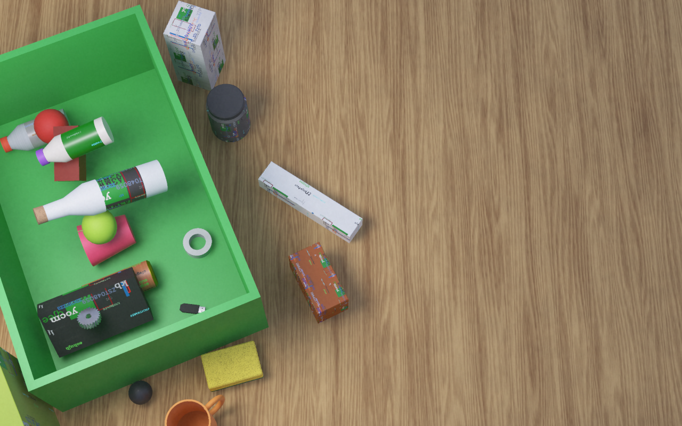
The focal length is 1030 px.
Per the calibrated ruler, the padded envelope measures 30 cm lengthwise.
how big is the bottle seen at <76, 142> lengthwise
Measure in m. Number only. 0.14
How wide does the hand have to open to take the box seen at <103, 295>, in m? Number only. 0.1
